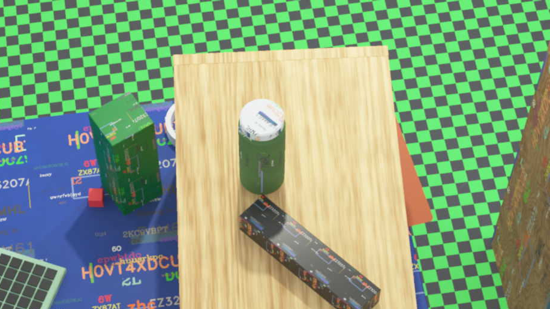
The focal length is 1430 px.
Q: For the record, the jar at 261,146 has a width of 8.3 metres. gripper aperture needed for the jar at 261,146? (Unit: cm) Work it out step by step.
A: 8.3 metres can't be right, so I'll go by the picture.
Distance from the camera ~ 182.5 cm
Edge pixels: (239, 147), (285, 147)
Size in pixels = 285 - 239 = 46 px
Physical size = distance from the camera * size in pixels / focal length = 182.5 * 46 / 1430 = 5.9 cm
